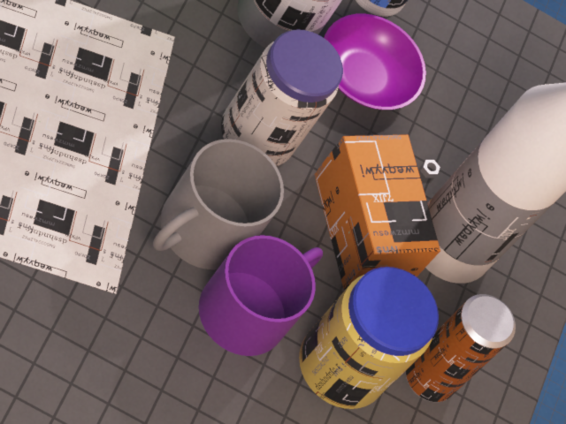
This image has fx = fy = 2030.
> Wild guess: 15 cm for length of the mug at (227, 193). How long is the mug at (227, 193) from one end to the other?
12 cm
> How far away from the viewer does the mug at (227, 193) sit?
193 cm
